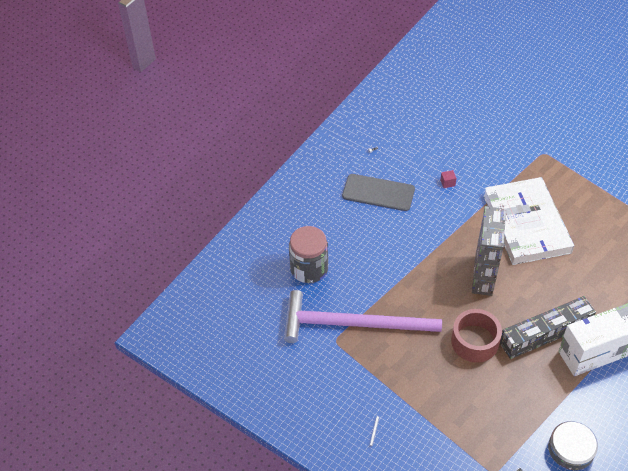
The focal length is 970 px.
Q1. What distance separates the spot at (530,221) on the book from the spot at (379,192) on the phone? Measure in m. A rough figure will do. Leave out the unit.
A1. 0.3

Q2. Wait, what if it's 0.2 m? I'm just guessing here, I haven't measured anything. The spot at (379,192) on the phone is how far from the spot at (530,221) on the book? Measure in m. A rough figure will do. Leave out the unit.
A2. 0.3

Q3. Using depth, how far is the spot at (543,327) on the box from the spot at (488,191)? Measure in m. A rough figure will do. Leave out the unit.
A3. 0.4

